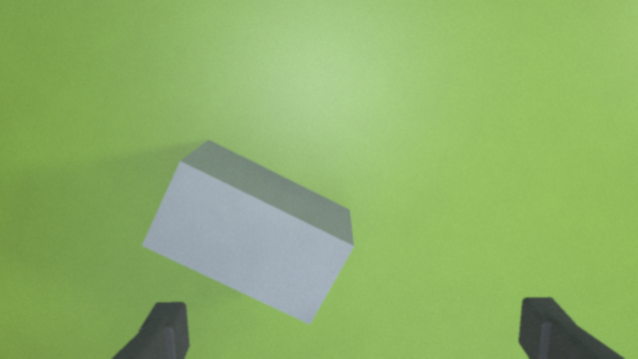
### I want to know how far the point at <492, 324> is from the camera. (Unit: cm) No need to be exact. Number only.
24

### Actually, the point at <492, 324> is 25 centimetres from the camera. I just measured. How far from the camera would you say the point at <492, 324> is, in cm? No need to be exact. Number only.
25

